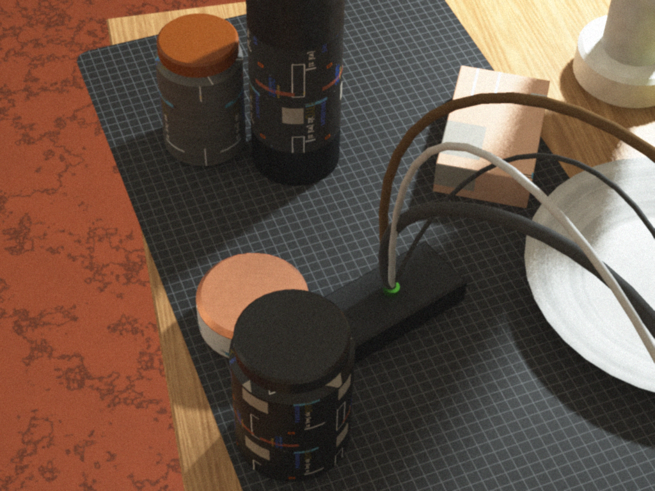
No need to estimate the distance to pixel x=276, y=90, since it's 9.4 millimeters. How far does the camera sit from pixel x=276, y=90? It looks closer to 981 millimeters, so I'd double-check that 9.4 millimeters.
